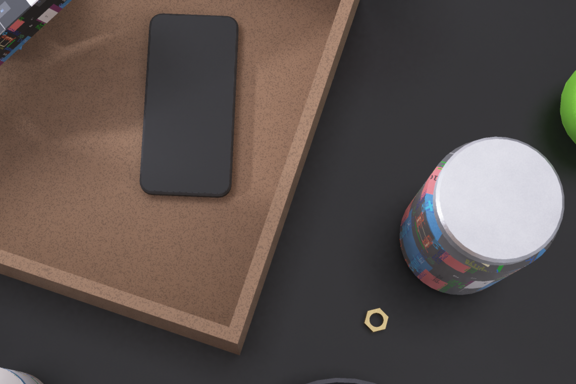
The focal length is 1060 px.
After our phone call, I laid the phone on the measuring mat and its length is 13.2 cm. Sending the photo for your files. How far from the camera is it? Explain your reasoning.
Real span = 13.2 cm (from the question)
Edge pixels: (184, 196), (193, 14)
Span in the image = √((193 - 184)² + (196 - 14)²) = 182 px
Distance from the camera = focal length · real span / span in the image = 1060 · 13.2 / 182 = 76.9 cm
